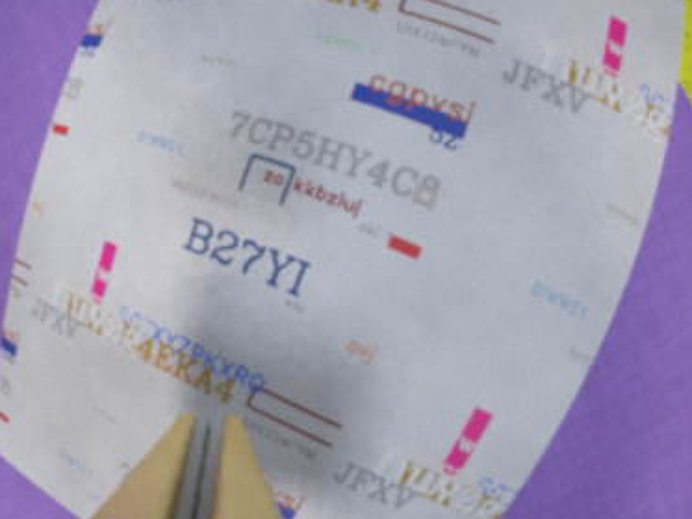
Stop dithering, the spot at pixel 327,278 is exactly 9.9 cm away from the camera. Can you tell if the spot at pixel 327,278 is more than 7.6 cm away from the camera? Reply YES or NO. YES
